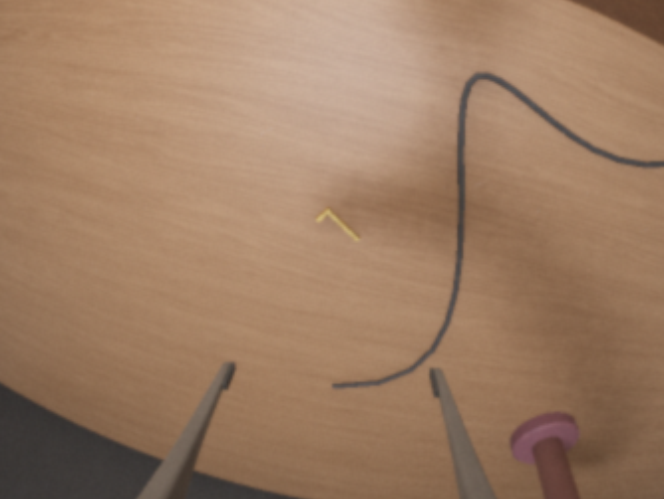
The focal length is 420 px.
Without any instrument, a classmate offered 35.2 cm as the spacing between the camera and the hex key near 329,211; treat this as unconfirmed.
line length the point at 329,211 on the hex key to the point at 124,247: 21.8 cm
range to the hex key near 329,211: 34 cm
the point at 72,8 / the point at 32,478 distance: 68.7 cm
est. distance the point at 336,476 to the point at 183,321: 31 cm
